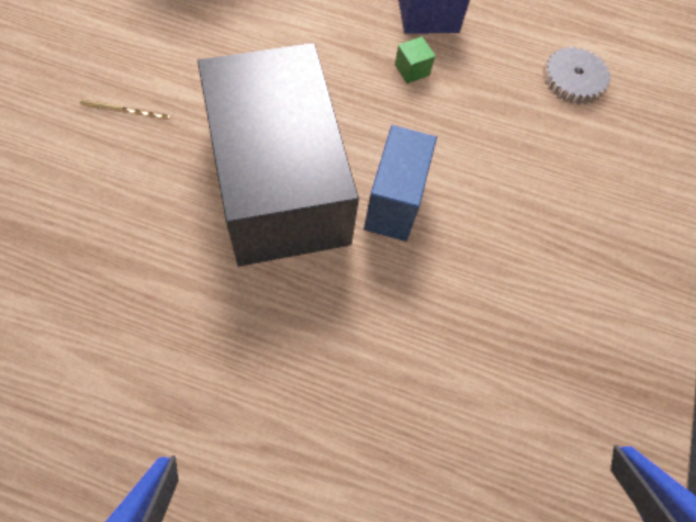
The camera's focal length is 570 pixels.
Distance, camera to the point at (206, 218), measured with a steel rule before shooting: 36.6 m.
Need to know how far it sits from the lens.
It looks closer to 36.6 cm, so I'd double-check that 36.6 m.
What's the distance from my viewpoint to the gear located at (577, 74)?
Approximately 42.6 cm.
